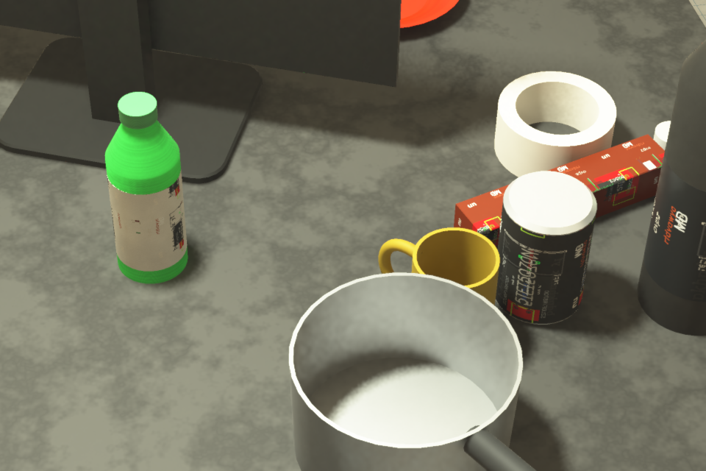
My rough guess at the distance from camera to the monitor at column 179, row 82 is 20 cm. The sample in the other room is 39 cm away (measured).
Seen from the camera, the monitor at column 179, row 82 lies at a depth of 151 cm.
